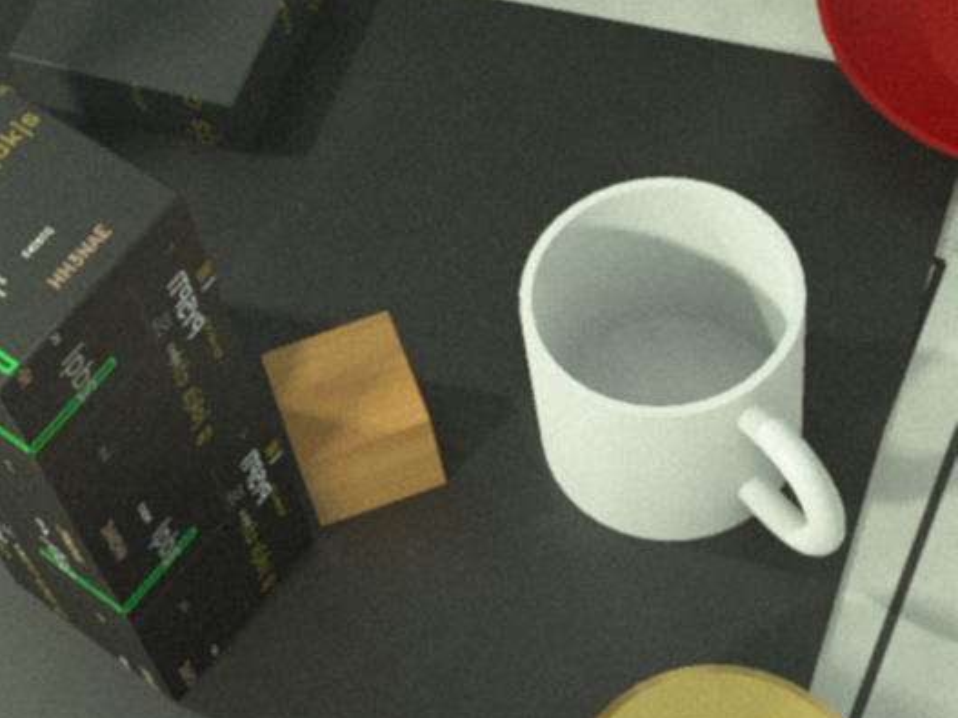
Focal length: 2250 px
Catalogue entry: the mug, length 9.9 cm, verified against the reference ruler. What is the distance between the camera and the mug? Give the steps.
Real size = 9.9 cm (given)
Opposite edges: (642, 179), (702, 534)
Size in the image = √((702 − 642)² + (534 − 179)²) = 360 px
Distance from the camera = focal length × real size ÷ size in the image = 2250 × 9.9 ÷ 360 = 61.9 cm
